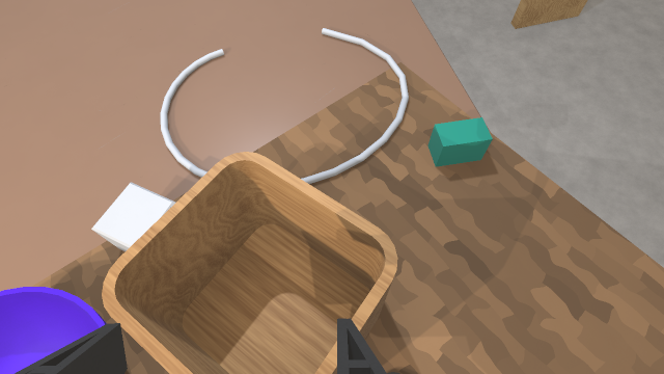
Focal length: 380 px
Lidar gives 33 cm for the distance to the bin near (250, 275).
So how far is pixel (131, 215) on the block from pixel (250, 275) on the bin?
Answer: roughly 11 cm
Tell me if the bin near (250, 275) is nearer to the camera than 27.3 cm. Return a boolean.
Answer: false
